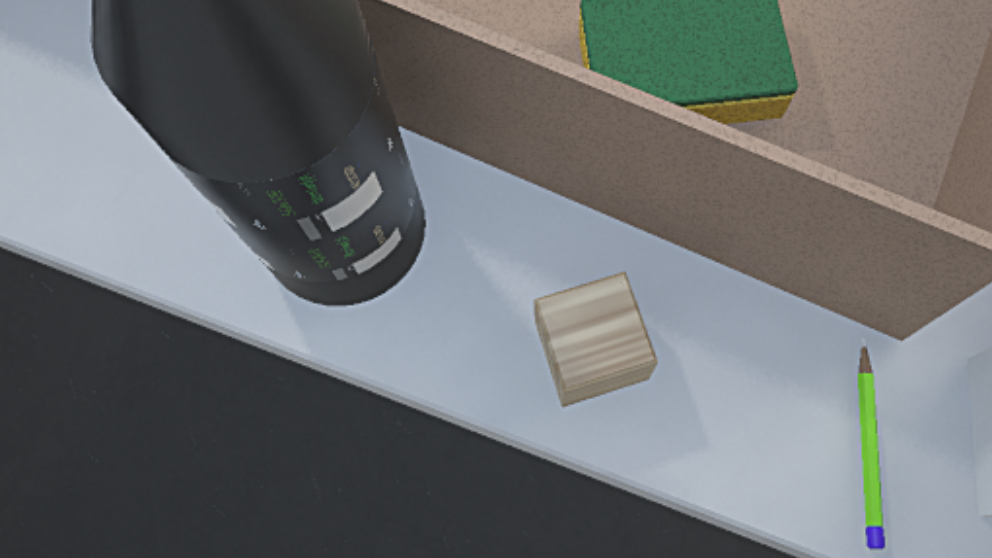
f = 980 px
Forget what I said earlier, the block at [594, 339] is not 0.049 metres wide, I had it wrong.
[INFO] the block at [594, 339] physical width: 0.042 metres
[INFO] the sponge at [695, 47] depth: 0.458 metres
